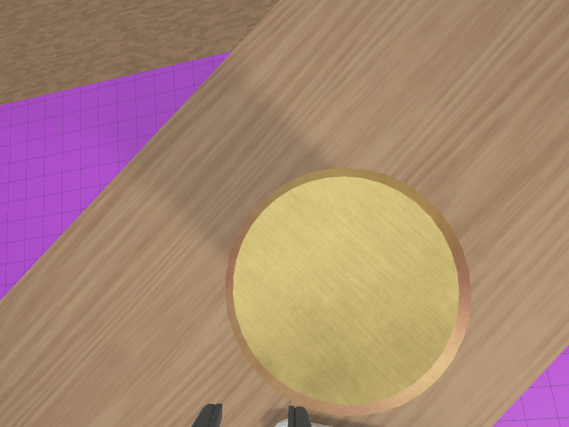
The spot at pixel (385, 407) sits 0.114 m from the camera.
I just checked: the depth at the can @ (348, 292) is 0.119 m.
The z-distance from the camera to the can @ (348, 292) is 0.119 m.
